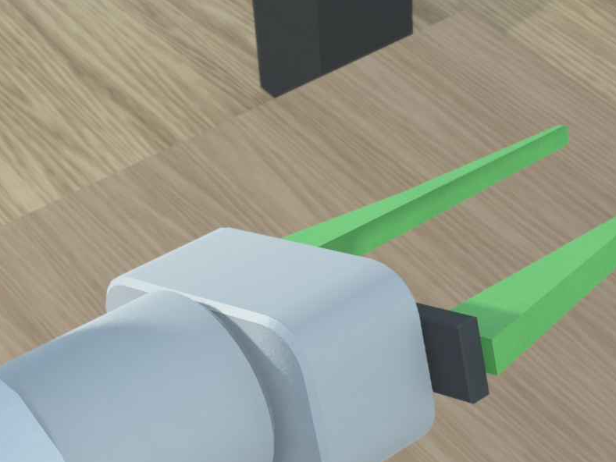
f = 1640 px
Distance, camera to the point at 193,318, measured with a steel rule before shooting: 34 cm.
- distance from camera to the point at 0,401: 30.5 cm.
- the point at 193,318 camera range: 34 cm.
